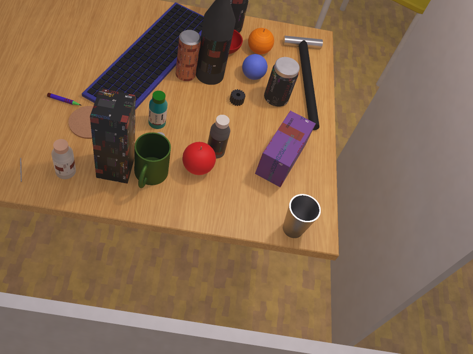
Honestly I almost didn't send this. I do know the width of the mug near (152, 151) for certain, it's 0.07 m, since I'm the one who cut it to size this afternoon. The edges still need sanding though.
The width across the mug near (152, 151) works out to 0.07 m.
